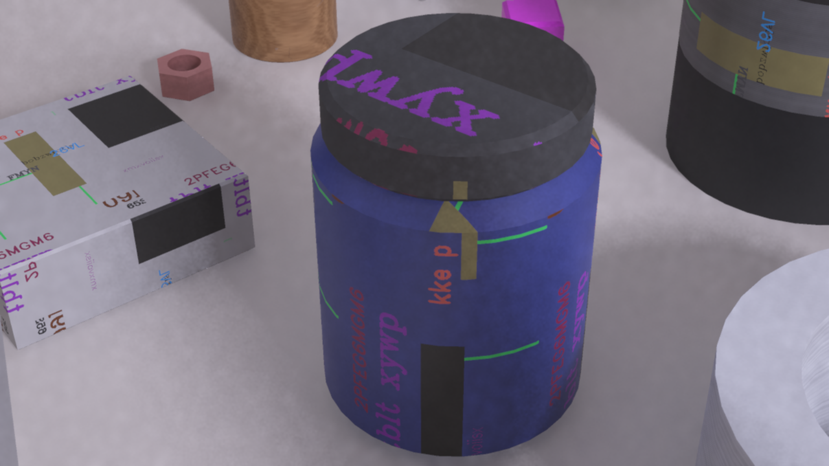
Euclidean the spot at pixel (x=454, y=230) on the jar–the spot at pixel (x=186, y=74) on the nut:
21.6 cm.
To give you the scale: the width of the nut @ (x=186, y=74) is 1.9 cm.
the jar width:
6.7 cm.
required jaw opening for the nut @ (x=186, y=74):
1.9 cm.
